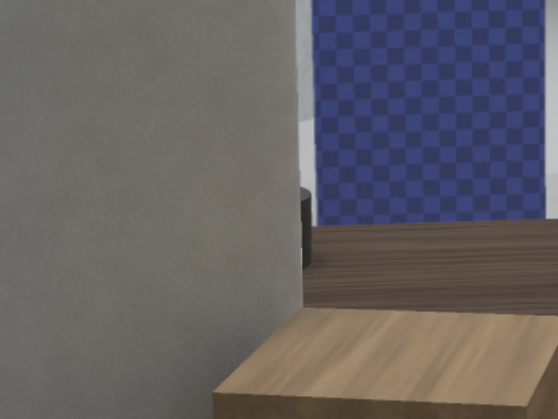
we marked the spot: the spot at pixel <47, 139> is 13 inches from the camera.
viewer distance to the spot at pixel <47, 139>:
13 inches.
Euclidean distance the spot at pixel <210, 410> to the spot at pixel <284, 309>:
1 inch.
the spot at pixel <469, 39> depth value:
131.4 inches.
